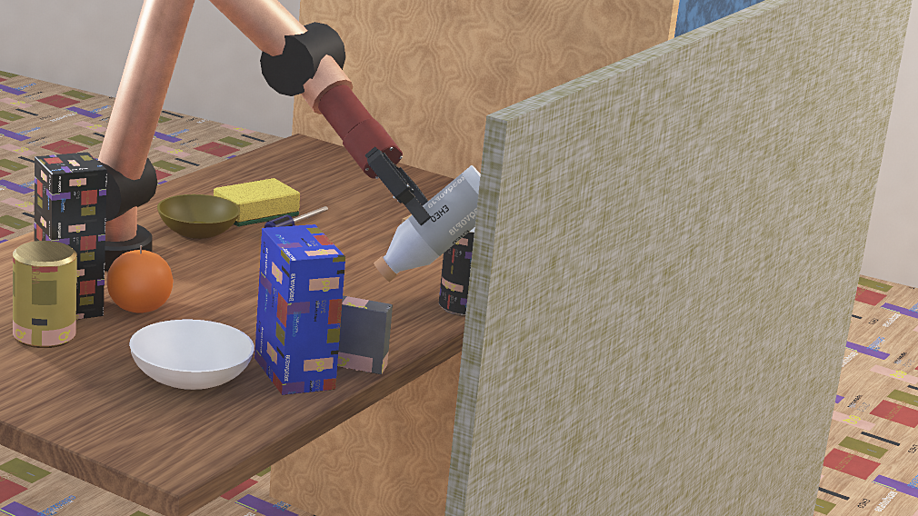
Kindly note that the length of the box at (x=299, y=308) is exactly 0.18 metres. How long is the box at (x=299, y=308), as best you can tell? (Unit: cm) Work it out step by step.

Physical size ~ 18.0 cm (your figure)
Answer: 18.0 cm
